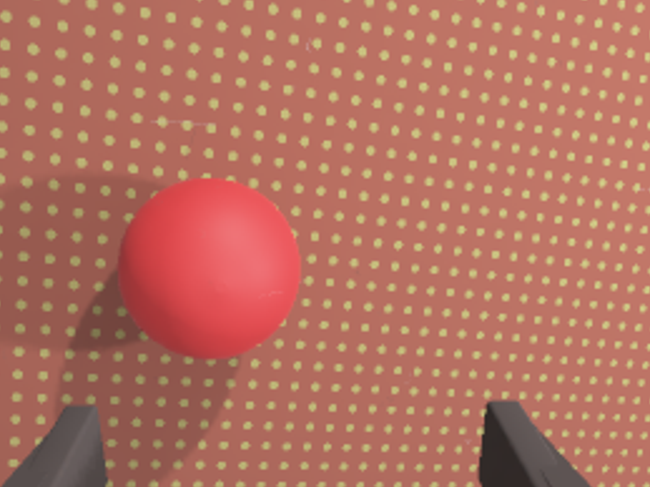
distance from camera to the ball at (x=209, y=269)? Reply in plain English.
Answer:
The distance between the lens and the ball at (x=209, y=269) is 19.8cm.
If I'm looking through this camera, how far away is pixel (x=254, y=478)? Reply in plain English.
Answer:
The camera depth at pixel (x=254, y=478) is 28.4cm.
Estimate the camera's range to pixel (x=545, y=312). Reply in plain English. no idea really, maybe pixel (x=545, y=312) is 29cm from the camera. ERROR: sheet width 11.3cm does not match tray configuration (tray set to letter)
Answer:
The camera sees pixel (x=545, y=312) at a depth of 31.4cm.
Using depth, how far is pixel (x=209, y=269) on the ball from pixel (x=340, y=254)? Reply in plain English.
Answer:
Taking depth into account, pixel (x=209, y=269) on the ball and pixel (x=340, y=254) are 9.3cm apart.
